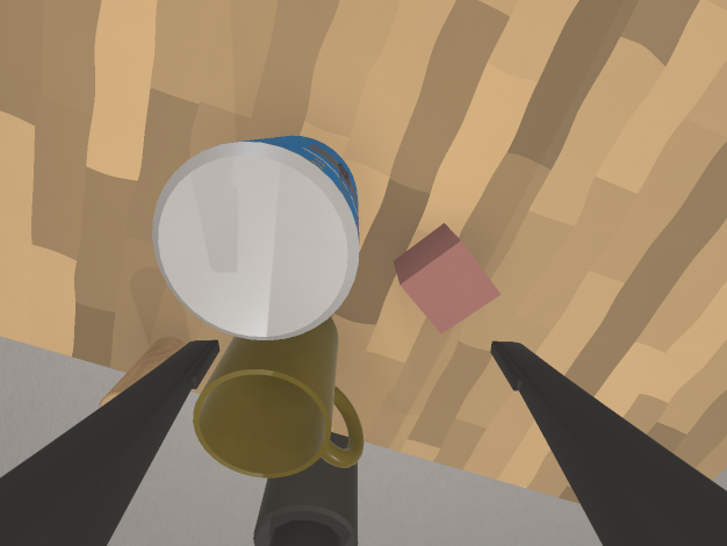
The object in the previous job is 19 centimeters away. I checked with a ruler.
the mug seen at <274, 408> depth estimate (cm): 25
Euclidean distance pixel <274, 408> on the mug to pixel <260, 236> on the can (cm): 16
